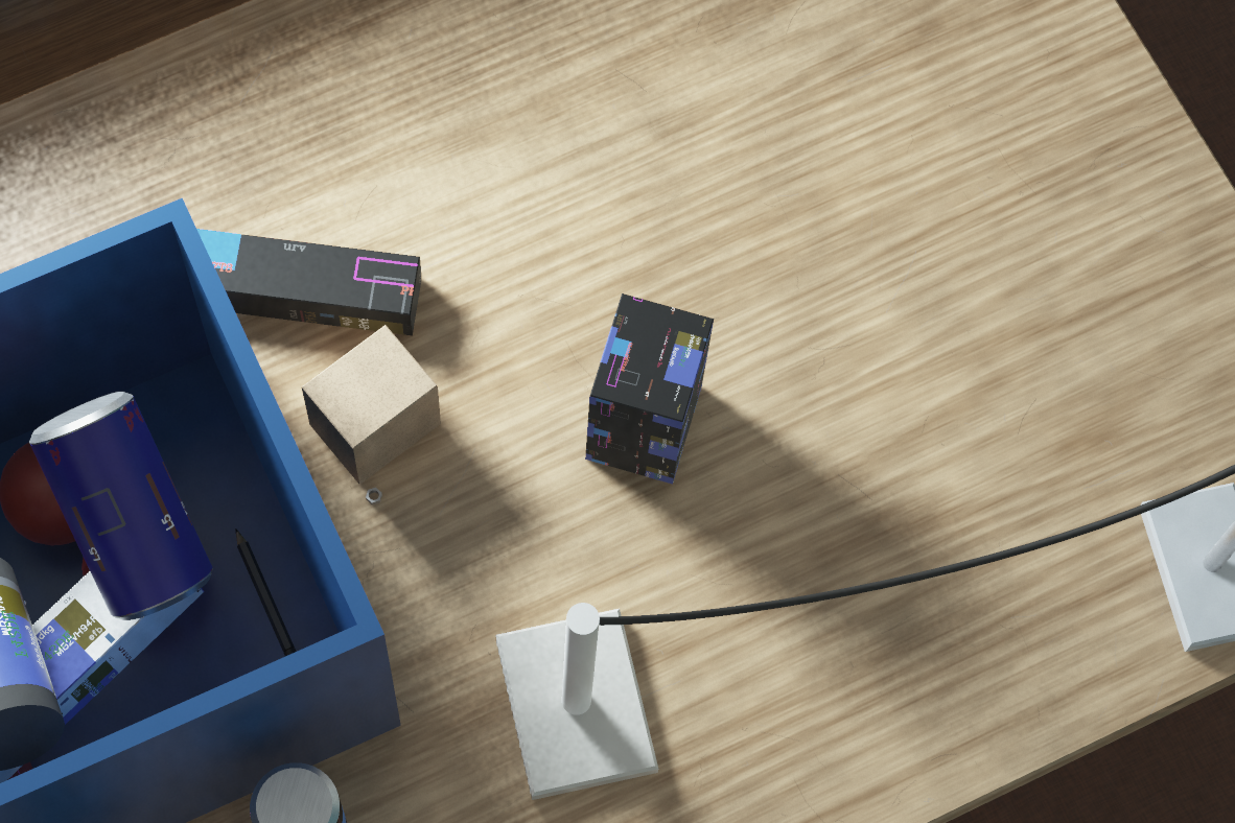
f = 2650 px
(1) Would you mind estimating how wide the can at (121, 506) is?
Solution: about 0.06 metres
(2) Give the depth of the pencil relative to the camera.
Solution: about 1.73 metres
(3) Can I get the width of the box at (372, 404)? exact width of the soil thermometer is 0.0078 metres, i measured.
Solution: about 0.08 metres
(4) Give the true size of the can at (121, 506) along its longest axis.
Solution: about 0.13 metres
